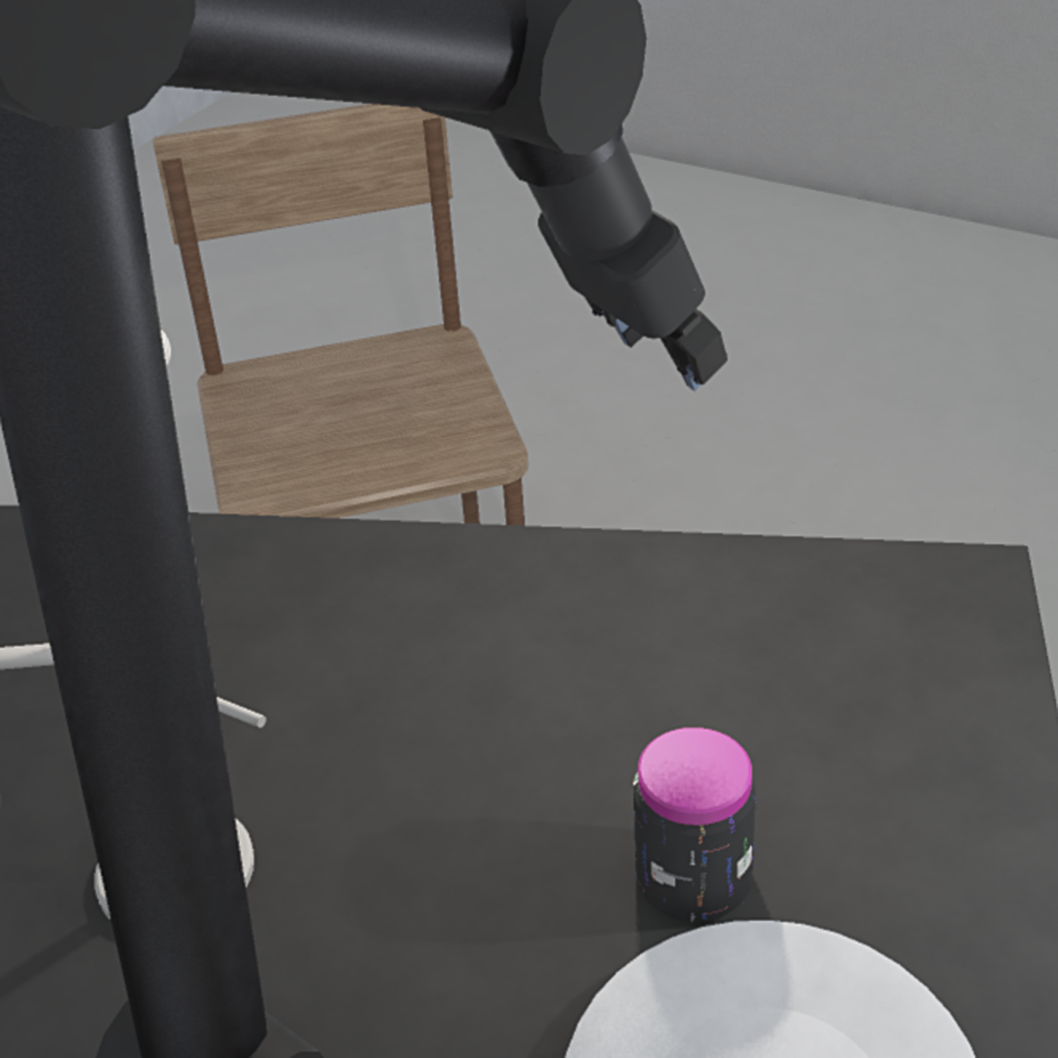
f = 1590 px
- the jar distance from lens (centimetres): 104.3
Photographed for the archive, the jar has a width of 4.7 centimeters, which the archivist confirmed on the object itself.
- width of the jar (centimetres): 4.7
